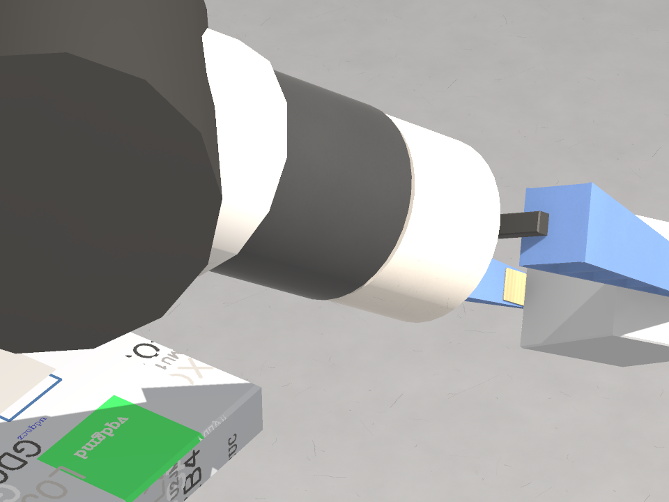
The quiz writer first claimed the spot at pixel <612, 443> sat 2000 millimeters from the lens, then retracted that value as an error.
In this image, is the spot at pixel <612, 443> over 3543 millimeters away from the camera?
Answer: No
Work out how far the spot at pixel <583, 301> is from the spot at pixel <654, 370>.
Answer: 1458 millimeters
